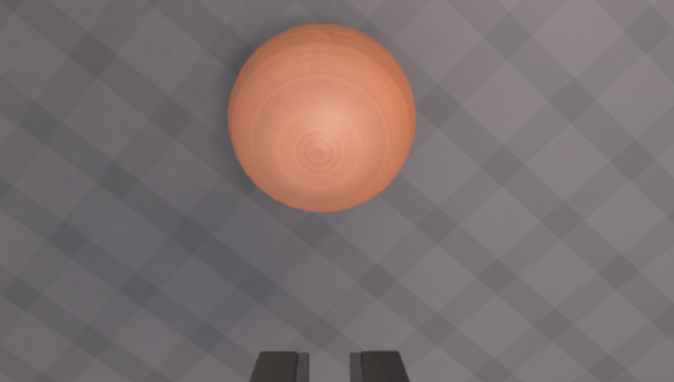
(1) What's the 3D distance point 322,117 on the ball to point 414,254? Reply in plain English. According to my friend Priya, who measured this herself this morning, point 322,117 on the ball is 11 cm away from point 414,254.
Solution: Point 322,117 on the ball and point 414,254 are 11 cm apart.
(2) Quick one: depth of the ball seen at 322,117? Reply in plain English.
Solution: The camera sees the ball seen at 322,117 at a depth of 22.8 cm.
